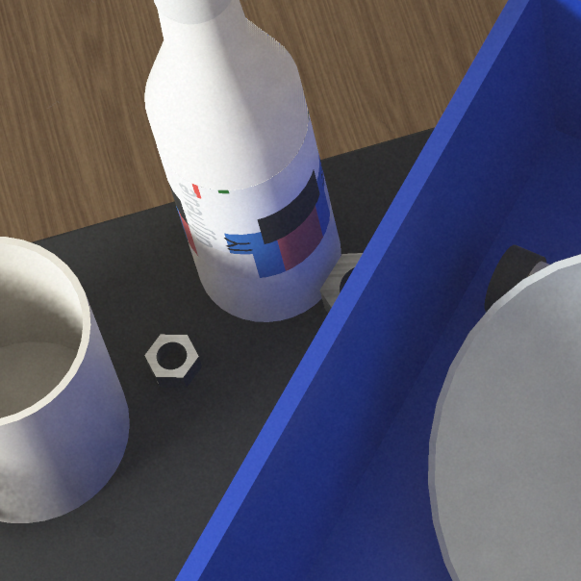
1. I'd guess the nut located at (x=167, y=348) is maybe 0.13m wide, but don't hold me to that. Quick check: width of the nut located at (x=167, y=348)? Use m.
0.02
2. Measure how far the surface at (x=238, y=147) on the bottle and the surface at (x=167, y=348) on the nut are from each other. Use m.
0.15
